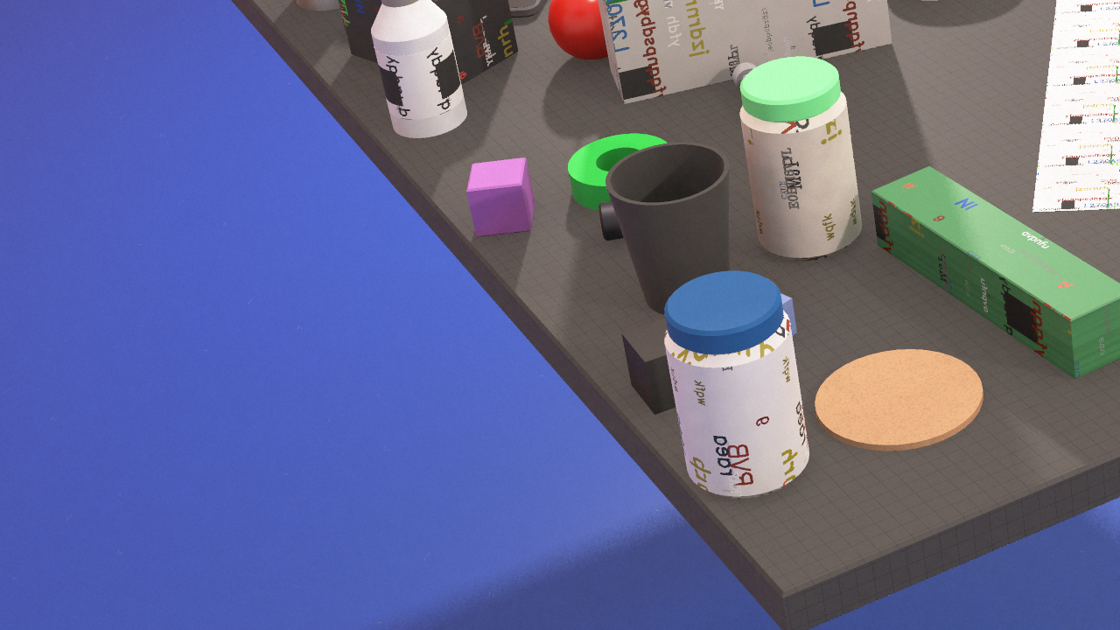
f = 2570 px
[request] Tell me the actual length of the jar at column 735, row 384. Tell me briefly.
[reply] Approximately 0.12 m.
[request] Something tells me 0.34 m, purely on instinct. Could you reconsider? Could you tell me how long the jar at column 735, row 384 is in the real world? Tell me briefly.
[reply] Looks like 0.12 m.
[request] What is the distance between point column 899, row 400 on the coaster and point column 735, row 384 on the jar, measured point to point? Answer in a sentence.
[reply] They're about 0.13 m apart.
